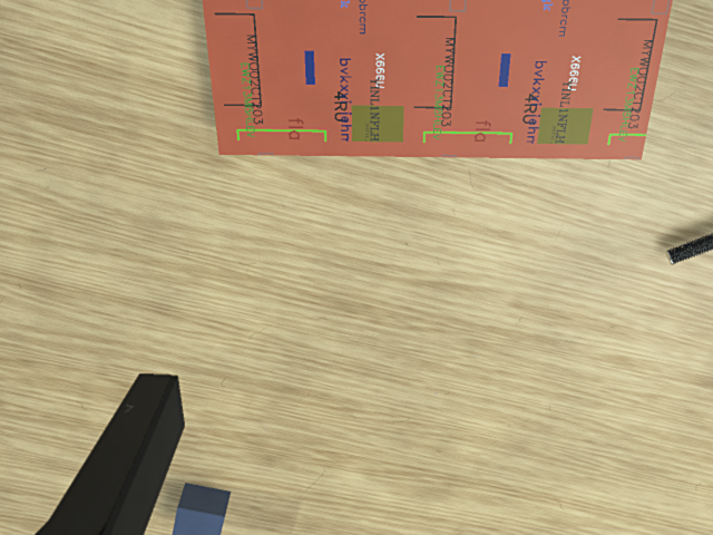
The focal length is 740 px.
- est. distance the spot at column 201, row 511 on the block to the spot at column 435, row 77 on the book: 34.3 cm
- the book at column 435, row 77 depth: 37.2 cm
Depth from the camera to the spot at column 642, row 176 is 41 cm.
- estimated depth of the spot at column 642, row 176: 41 cm
